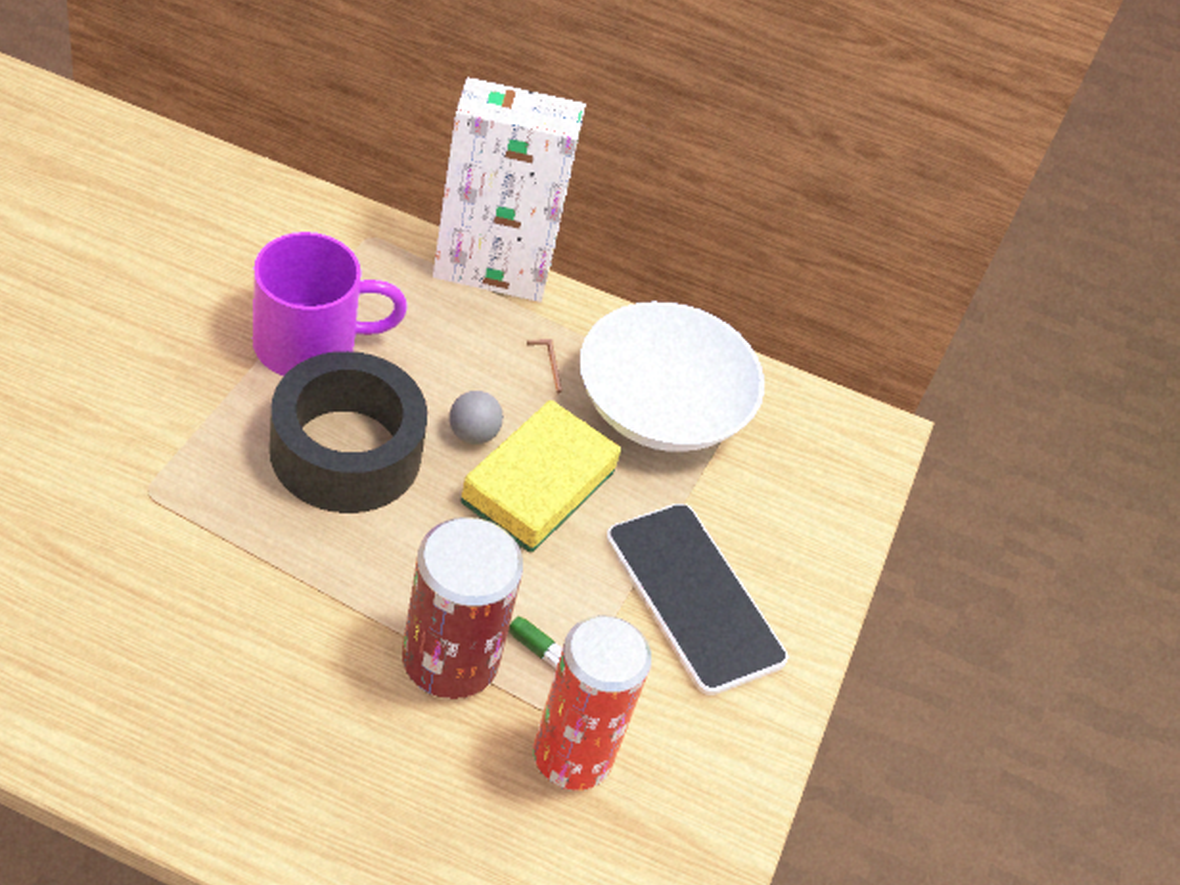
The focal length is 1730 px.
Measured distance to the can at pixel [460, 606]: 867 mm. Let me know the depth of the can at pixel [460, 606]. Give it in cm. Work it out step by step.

Distance = 86.7 cm (as stated)
No estimate is needed, so the answer is 86.7 cm.
